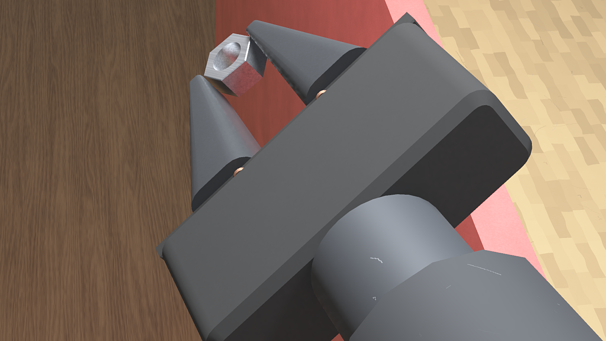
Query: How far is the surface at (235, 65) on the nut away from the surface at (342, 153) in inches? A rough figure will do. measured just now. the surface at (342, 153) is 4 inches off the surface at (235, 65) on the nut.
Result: 4
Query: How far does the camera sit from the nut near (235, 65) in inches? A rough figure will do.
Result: 17
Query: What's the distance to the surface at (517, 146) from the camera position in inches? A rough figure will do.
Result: 13
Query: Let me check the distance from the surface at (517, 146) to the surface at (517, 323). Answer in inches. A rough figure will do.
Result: 3
